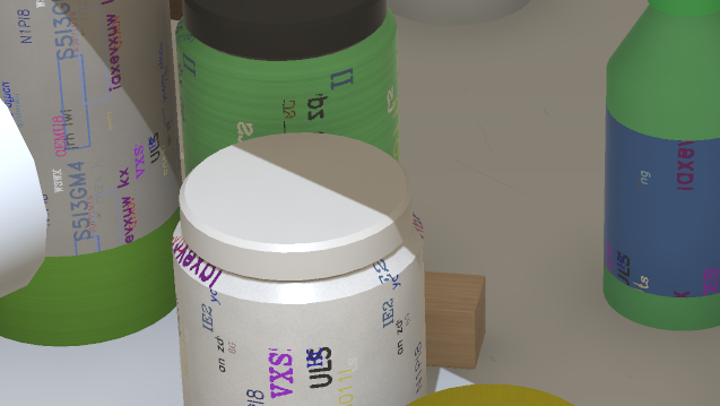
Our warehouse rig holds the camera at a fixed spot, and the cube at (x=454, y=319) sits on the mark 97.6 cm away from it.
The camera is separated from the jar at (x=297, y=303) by 88.7 cm.
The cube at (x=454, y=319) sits 97.6 cm from the camera.
